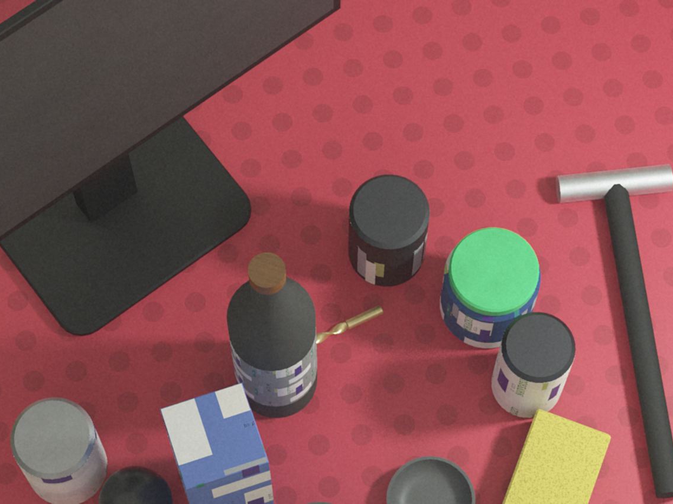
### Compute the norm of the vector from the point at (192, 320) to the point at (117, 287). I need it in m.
0.08

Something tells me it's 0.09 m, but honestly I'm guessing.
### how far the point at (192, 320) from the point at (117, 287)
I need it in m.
0.08

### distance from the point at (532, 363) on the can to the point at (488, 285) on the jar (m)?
0.09

